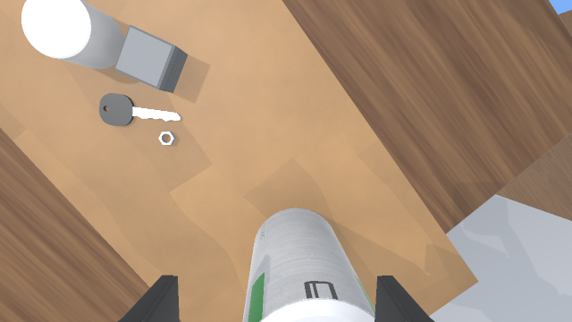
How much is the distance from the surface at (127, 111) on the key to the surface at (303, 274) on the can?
I get 17 cm.
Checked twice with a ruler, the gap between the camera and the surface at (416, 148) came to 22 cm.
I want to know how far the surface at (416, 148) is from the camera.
22 cm from the camera.
